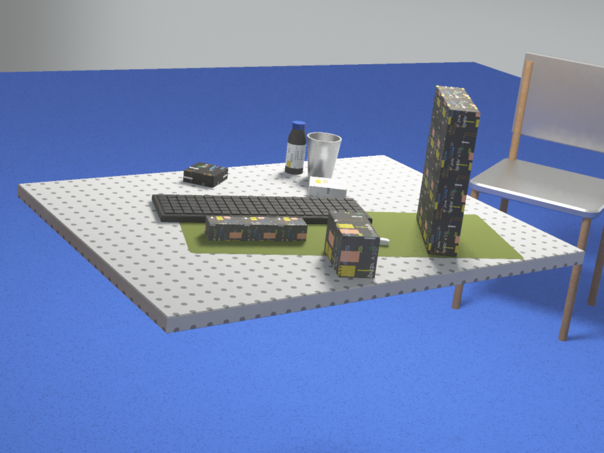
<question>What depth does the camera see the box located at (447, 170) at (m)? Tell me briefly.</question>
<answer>The box located at (447, 170) sits 2.1 m from the camera.</answer>
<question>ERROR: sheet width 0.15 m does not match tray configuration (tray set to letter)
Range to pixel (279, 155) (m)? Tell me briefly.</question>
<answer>Pixel (279, 155) has a depth from the camera of 5.4 m.</answer>
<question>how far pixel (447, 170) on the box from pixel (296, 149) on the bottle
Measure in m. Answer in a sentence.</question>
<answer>The direct distance between pixel (447, 170) on the box and pixel (296, 149) on the bottle works out to 0.5 m.</answer>
